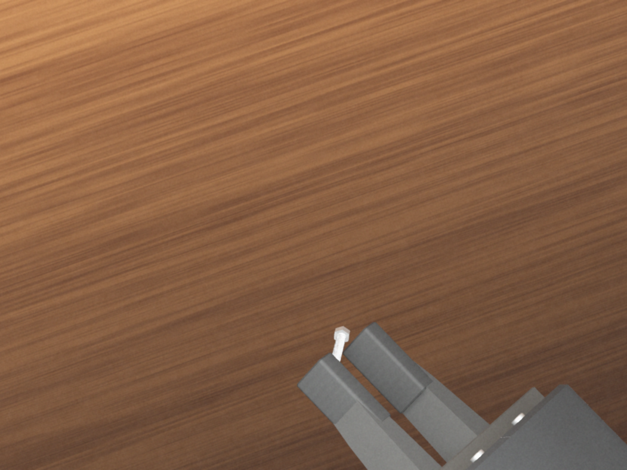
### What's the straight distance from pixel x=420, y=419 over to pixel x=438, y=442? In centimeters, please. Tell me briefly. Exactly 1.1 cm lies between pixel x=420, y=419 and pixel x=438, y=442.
Straight line: 1.1 cm.

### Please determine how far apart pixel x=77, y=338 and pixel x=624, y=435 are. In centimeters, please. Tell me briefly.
I get 72.9 cm.

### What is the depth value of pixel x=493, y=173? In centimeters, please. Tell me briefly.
That's 101.9 cm.

